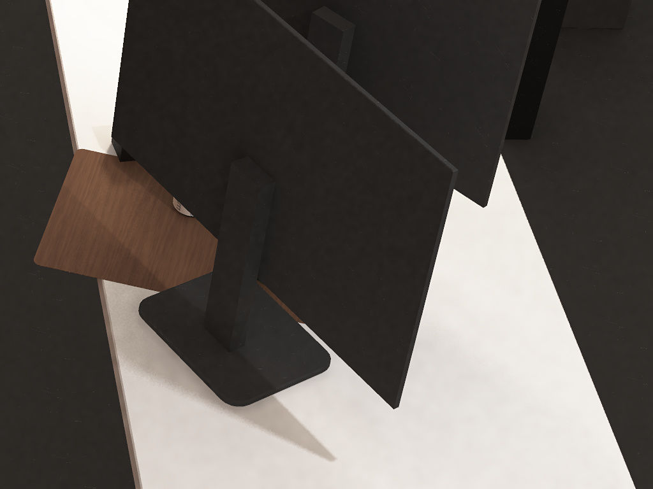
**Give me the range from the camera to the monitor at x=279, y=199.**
2.78 m

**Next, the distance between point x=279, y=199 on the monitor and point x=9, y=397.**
1.26 m

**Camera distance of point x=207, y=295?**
3 m

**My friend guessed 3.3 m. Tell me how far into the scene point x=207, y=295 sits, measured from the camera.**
3 m

